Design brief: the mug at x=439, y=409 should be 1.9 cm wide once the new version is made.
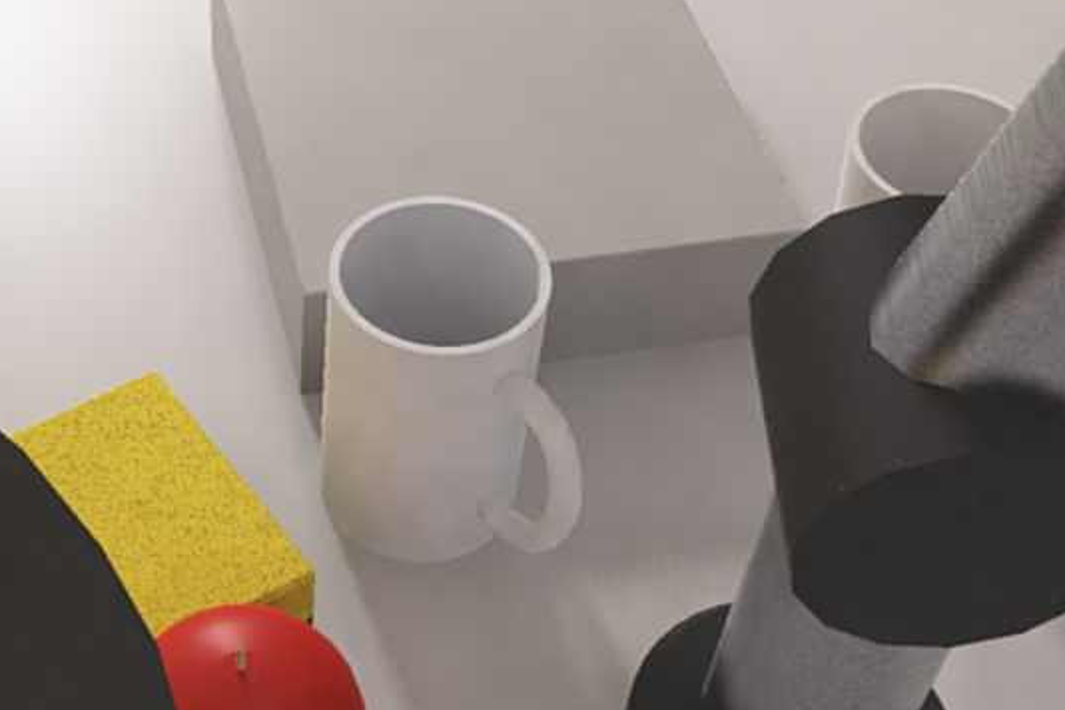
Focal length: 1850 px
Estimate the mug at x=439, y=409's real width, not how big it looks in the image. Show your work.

Distance ≈ 57.4 cm
Endpoints: (326, 379), (533, 379)
Size in the image = 533 - 326 = 207 px
Actual size = distance * size in the image / focal length = 57.4 * 207 / 1850 = 6.4 cm
